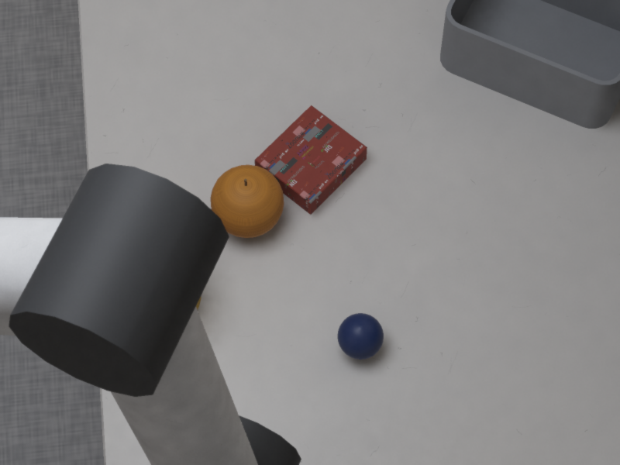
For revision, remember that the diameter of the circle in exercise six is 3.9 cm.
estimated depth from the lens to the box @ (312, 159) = 153 cm
